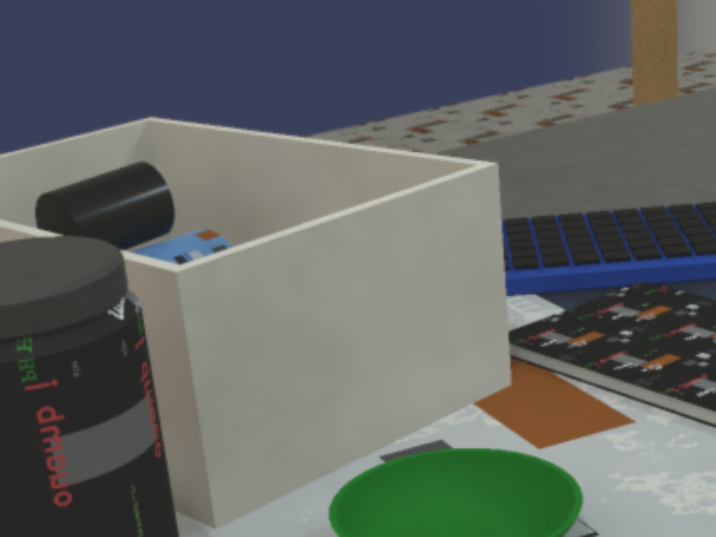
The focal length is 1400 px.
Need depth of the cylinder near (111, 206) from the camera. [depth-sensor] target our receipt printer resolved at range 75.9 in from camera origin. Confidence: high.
Looks like 30.7 in.
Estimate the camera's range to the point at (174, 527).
Looks like 20.2 in.
